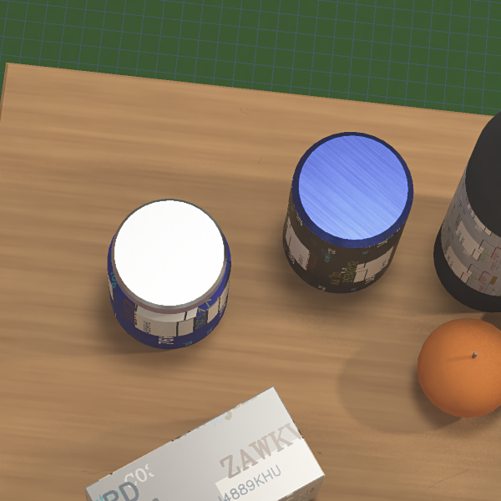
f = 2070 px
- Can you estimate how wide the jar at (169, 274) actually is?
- Approx. 7 cm.
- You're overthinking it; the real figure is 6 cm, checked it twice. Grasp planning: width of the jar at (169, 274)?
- 6 cm.
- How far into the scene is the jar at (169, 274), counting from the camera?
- Approx. 101 cm.
